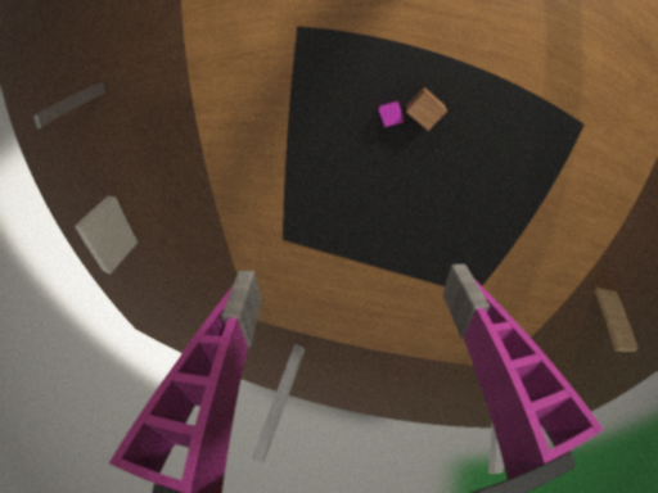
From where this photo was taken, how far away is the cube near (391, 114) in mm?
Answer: roughly 293 mm
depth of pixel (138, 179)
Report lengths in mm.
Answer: roughly 1537 mm
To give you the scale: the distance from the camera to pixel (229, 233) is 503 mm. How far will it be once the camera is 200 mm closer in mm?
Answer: 303 mm
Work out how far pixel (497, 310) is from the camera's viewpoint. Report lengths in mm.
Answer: roughly 84 mm
